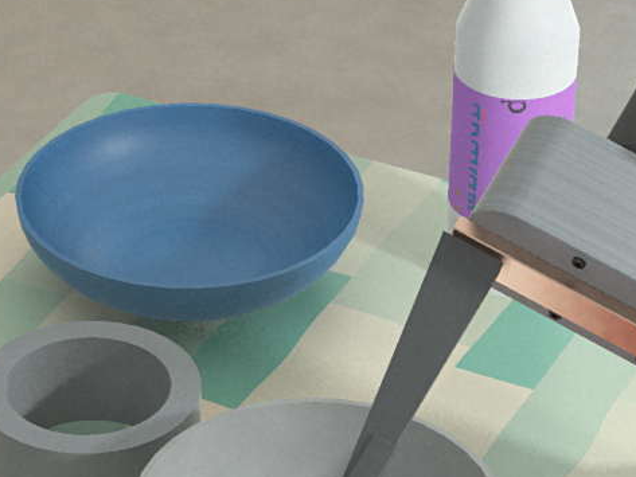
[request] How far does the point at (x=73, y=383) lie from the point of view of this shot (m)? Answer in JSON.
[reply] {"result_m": 1.38}
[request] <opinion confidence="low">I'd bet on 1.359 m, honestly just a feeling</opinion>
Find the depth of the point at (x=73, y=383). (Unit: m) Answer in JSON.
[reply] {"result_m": 1.38}
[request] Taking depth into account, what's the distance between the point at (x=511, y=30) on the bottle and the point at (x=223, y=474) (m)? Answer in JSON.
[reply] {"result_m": 0.269}
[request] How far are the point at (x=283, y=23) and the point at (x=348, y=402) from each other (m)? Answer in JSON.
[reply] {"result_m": 1.788}
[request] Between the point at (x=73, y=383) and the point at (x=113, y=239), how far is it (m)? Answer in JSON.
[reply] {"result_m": 0.153}
